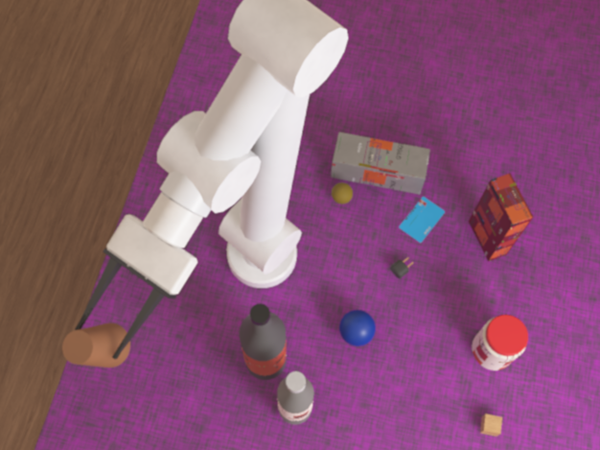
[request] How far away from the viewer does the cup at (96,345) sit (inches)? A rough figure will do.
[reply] 44 in
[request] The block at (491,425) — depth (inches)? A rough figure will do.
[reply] 55 in
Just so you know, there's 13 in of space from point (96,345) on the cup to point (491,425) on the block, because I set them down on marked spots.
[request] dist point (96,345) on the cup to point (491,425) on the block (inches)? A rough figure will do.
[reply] 13 in
